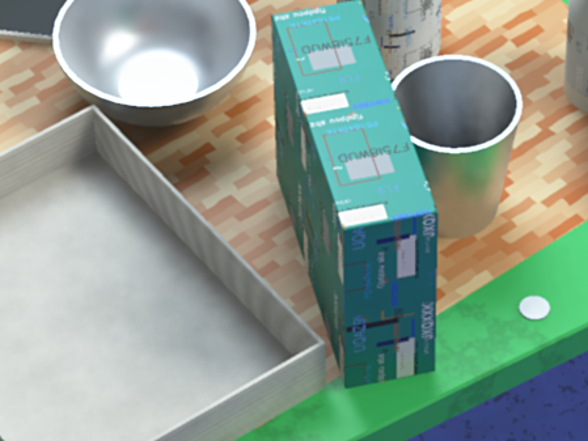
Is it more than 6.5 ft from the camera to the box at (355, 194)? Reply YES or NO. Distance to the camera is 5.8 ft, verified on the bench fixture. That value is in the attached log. NO
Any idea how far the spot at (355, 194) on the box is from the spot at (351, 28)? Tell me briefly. Straight line: 0.4 ft.
